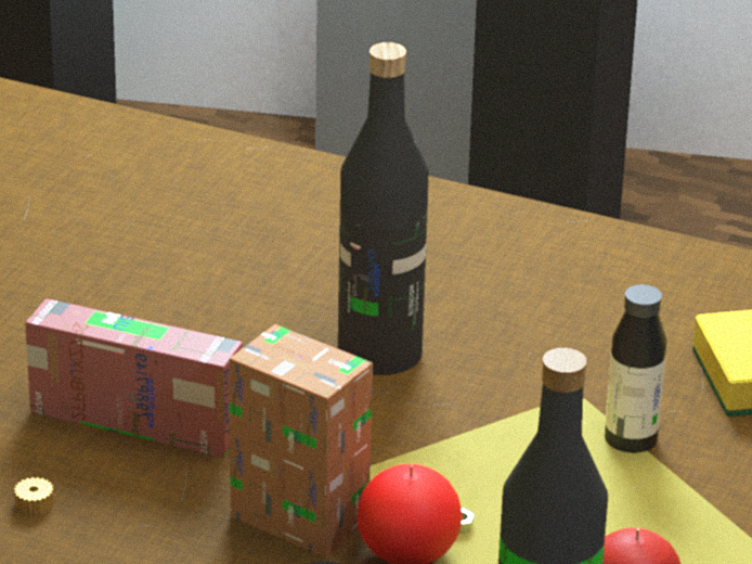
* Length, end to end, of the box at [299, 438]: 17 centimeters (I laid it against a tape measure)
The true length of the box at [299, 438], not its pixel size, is 17 centimeters.
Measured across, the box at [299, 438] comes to 11 centimeters.
